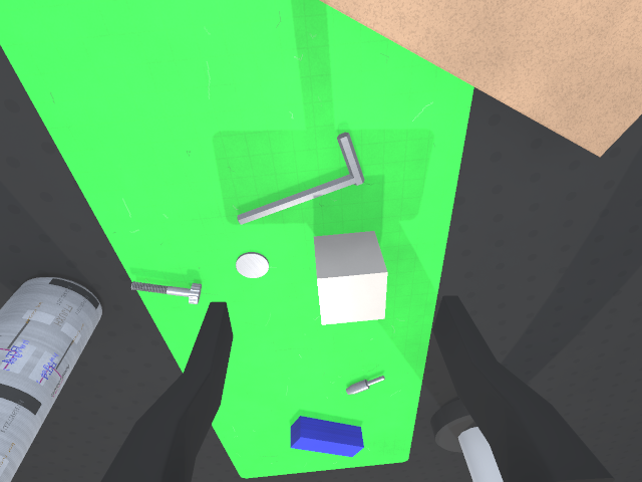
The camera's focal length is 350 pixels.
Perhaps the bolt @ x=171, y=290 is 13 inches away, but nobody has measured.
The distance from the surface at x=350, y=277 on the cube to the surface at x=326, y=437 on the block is 10 inches.
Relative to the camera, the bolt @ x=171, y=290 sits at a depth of 10 inches.
